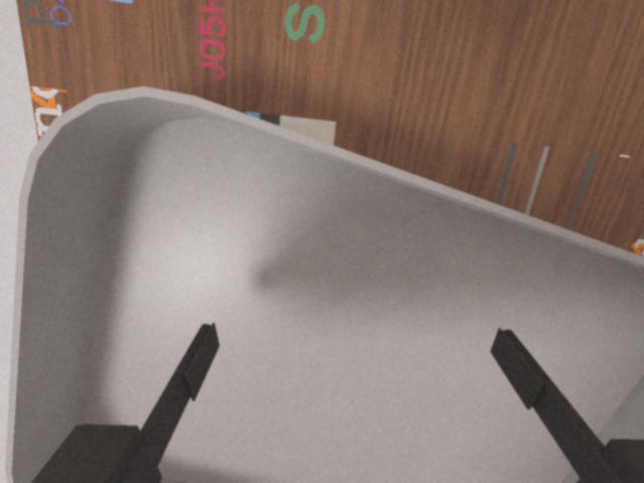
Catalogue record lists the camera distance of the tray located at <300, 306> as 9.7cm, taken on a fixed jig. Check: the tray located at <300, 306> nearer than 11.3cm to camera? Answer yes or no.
Yes.
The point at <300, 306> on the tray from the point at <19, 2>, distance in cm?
It comes to 11.6cm.
